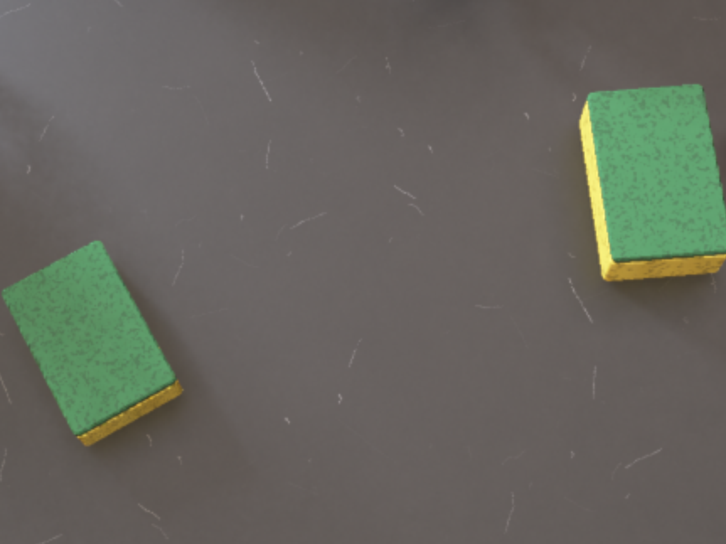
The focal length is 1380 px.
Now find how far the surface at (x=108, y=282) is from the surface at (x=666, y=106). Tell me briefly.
Approximately 301 mm.
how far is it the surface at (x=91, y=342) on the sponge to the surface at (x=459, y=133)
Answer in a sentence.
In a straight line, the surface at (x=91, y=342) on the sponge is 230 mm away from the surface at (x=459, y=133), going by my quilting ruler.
The answer is 230 mm.
